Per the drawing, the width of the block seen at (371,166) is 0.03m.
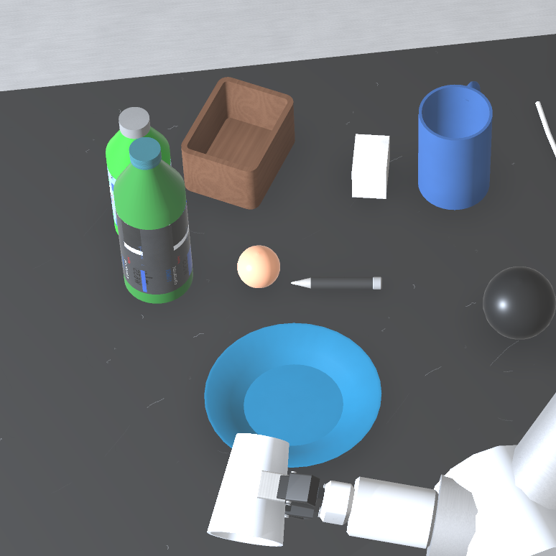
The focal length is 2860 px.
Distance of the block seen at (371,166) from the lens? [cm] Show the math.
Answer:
Real span = 3.0 cm (as stated)
Endpoints: (353, 165), (388, 167)
Span in the image = sqrt((388 - 353)^2 + (167 - 165)^2) = 35 px
Depth = focal length * real span / span in the image = 2860 * 3.0 / 35 = 245.1 cm
